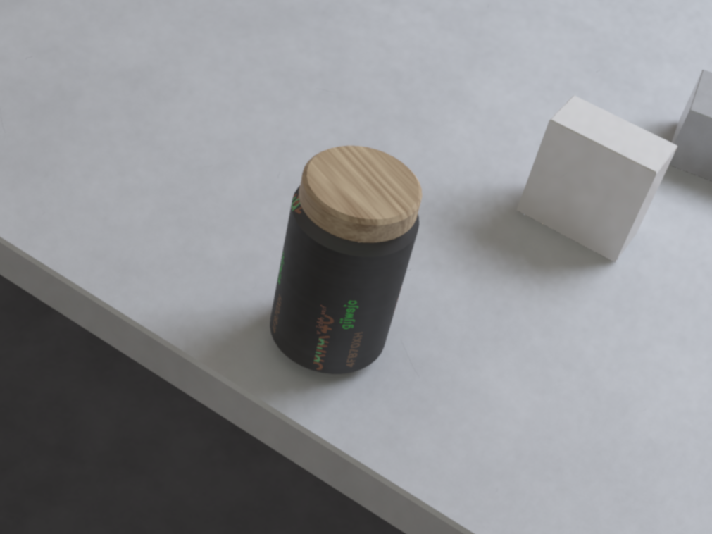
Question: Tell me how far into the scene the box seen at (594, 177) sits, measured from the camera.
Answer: 27in

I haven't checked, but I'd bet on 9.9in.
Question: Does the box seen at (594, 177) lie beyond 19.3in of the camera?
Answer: yes

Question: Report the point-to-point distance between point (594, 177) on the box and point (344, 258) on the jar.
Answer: 8.6in

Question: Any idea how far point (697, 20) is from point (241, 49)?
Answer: 16.3in

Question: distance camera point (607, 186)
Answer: 27in

